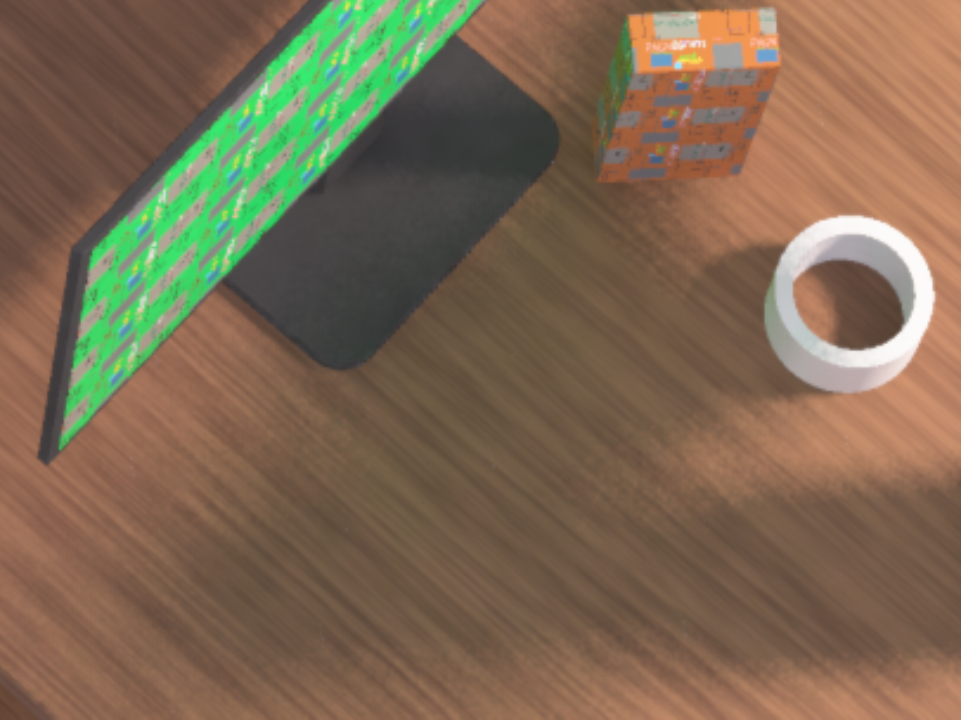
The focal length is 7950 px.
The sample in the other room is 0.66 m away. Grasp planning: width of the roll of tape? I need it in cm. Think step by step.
Distance from the camera ≈ 486.2 cm
Opposite edges: (777, 272), (919, 336)
Apparent span = √((919 - 777)² + (336 - 272)²) = 156 px
True span = distance from the camera · apparent span / focal length = 486.2 · 156 / 7950 = 9.5 cm
